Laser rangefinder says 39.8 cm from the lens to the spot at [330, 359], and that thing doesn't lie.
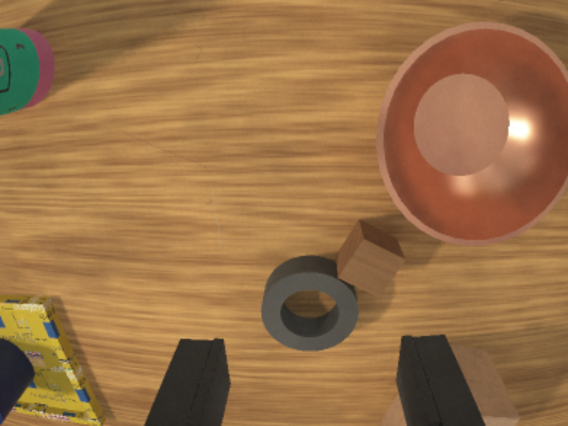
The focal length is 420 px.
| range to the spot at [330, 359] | 39.8 cm |
